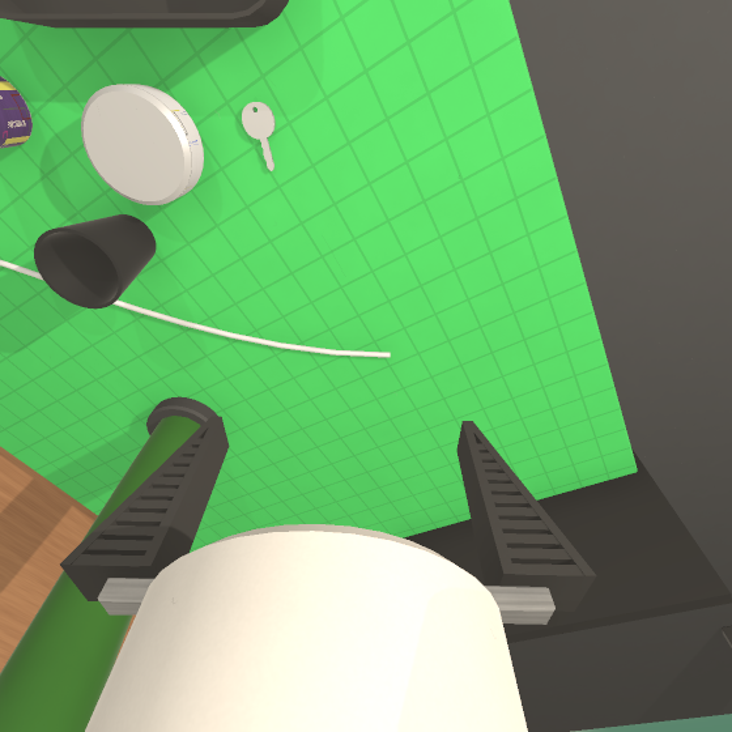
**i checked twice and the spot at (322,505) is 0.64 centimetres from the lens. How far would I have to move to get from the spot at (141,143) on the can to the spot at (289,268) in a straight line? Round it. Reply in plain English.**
Close to 15 centimetres.

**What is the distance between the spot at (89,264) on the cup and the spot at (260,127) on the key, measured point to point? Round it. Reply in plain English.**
About 20 centimetres apart.

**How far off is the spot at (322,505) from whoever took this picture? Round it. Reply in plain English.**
That 0.64 centimetres doesn't fit this picture. I'd estimate 61 centimetres.

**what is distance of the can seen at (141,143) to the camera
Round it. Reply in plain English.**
Maybe 32 centimetres.

